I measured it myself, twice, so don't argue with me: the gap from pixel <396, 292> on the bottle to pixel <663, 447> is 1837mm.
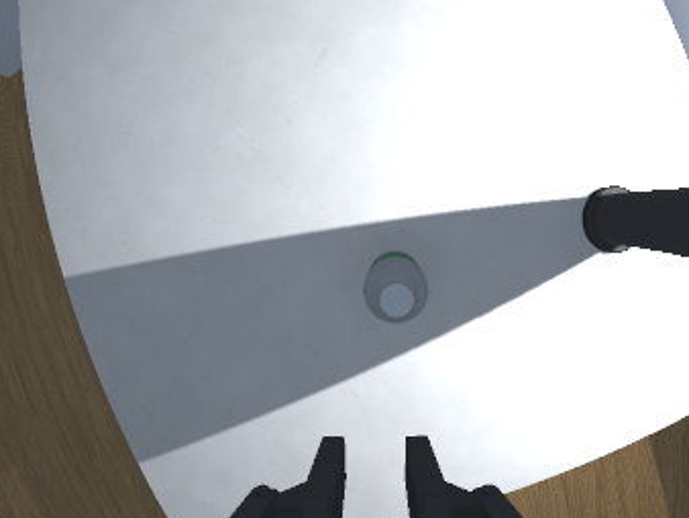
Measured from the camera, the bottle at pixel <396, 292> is 532mm away.
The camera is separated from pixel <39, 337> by 1775mm.
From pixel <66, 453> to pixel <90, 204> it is 1694mm.
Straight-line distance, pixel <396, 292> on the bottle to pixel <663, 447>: 1837mm.
